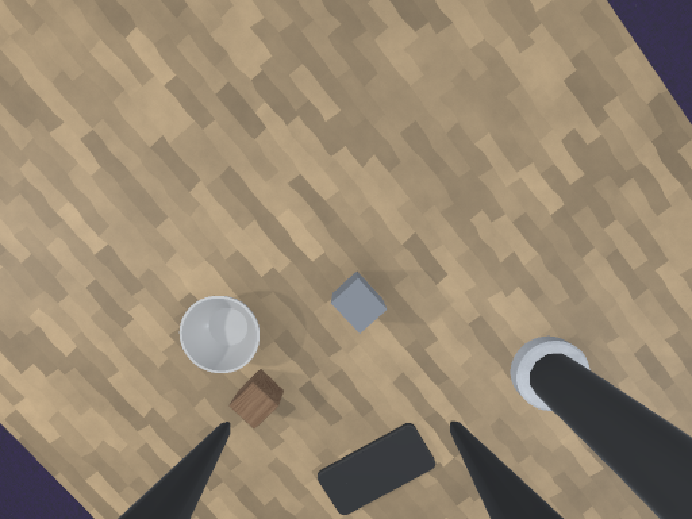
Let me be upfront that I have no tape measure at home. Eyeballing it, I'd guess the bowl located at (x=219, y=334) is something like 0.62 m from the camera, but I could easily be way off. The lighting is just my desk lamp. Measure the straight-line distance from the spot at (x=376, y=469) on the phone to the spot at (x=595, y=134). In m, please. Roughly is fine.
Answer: 0.49
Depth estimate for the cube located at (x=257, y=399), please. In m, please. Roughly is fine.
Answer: 0.44
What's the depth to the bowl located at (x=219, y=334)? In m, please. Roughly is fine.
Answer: 0.47
